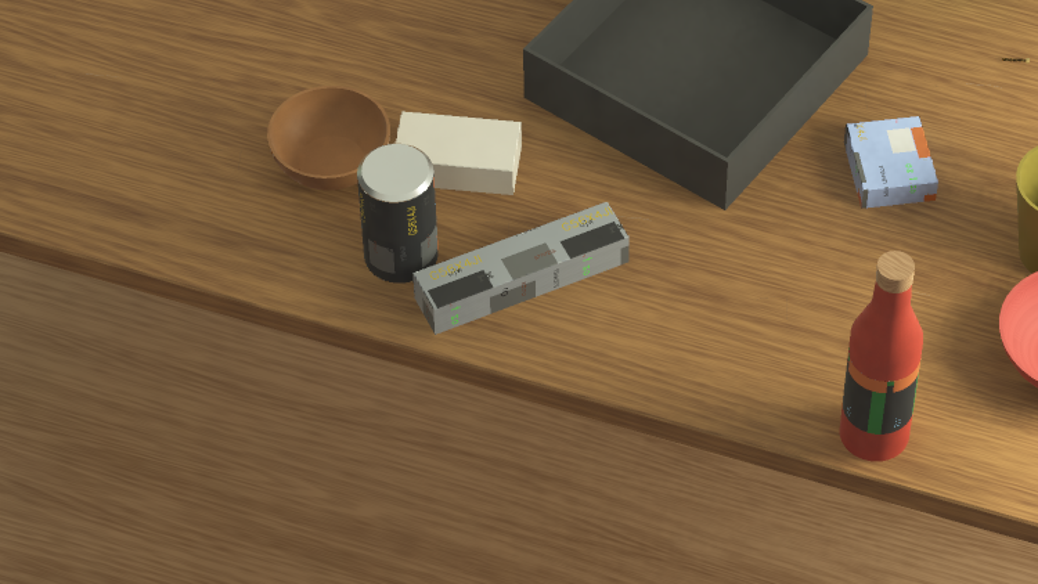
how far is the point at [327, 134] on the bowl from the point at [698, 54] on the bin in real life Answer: 0.36 m
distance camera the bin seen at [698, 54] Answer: 2.88 m
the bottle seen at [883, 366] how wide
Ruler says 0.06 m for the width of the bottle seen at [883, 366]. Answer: 0.06 m
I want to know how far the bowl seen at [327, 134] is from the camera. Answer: 2.92 m
